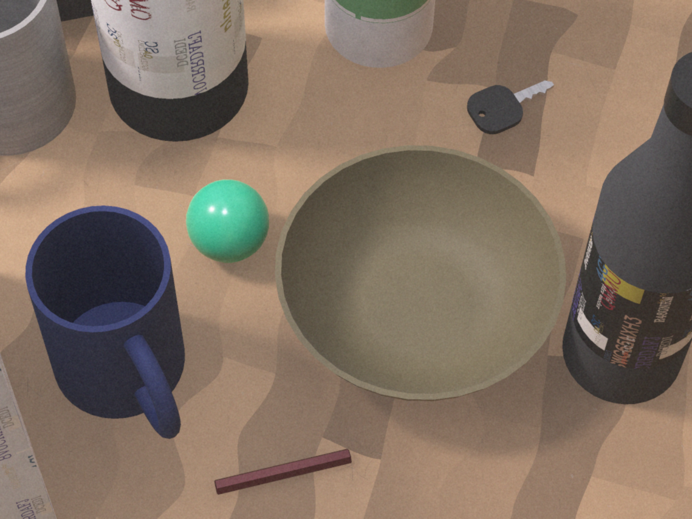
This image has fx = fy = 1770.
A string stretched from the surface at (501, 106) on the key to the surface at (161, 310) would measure 9.8 in.
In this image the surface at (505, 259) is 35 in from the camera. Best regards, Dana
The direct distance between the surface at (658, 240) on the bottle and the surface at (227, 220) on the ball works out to 9 in.
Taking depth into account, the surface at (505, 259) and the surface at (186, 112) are 7.1 in apart.
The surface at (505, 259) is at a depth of 35 in.
